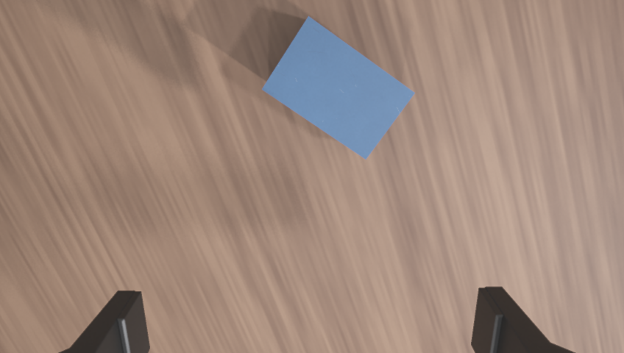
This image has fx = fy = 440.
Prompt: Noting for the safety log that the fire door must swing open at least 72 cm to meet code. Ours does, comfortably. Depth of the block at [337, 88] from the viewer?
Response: approximately 17.8 cm

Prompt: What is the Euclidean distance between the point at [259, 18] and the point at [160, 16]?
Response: approximately 4.4 cm

